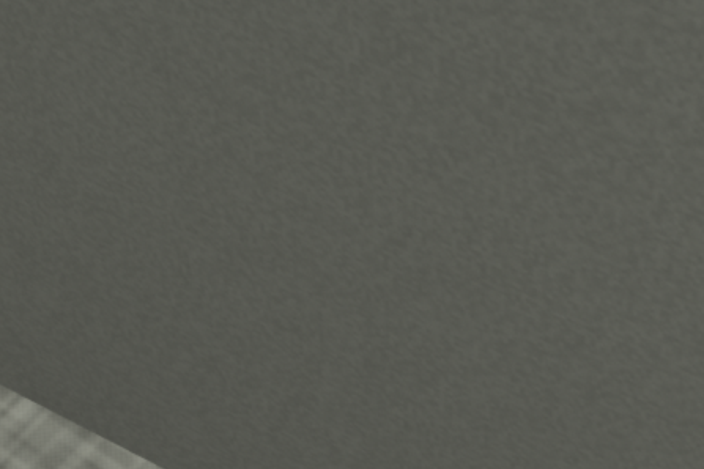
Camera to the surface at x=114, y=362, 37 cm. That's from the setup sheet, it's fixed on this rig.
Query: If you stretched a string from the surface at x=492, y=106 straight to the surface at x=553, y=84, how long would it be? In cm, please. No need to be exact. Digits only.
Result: 1
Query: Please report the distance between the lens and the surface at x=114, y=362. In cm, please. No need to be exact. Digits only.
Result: 37
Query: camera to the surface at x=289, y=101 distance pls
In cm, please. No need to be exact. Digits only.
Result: 29
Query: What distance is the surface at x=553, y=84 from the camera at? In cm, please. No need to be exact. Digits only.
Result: 26
